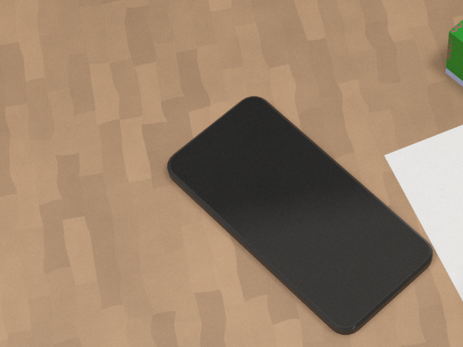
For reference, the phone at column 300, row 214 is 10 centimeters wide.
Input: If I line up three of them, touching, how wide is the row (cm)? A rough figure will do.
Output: 30 centimeters
